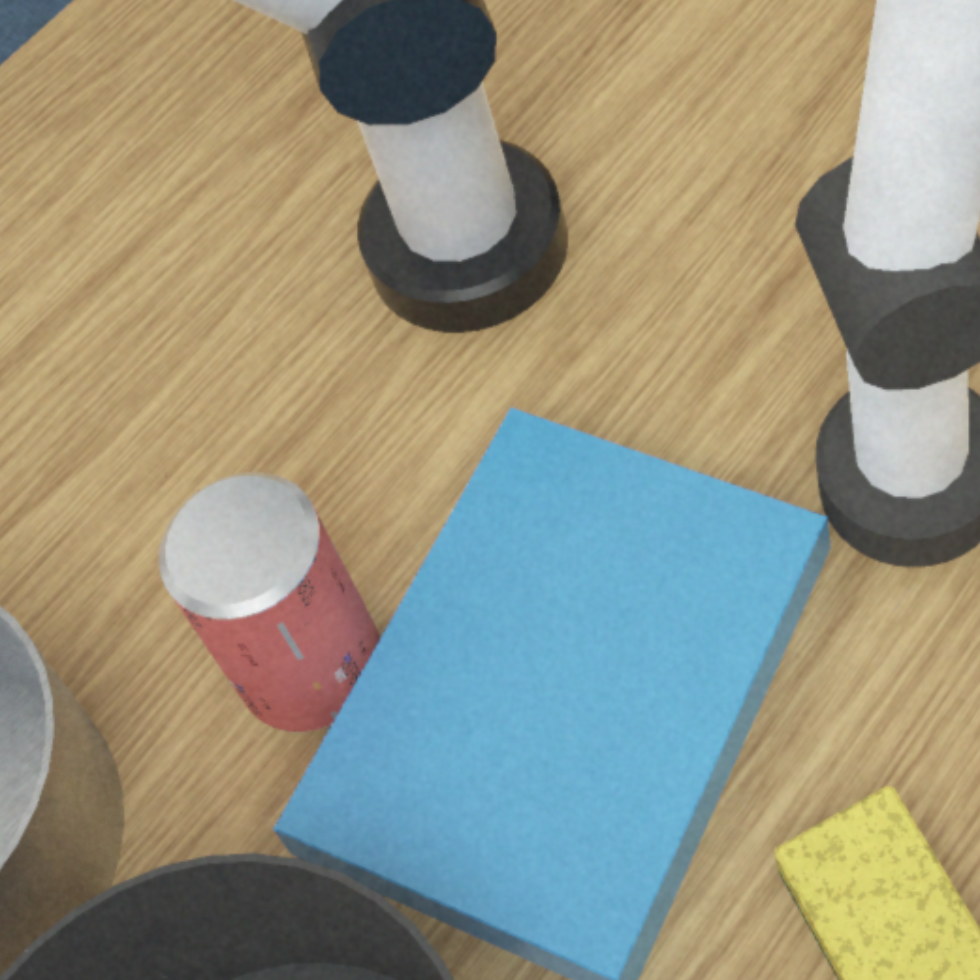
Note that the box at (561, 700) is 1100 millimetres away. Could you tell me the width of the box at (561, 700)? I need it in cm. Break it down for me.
Depth = 110.0 cm (from the question)
Endpoints: (396, 613), (733, 763)
Size in pixels = √((733 - 396)² + (763 - 613)²) = 369 px
Focal length ≈ 2080 px
Physical size = depth · size in pixels / focal length = 110.0 · 369 / 2080 = 19.5 cm
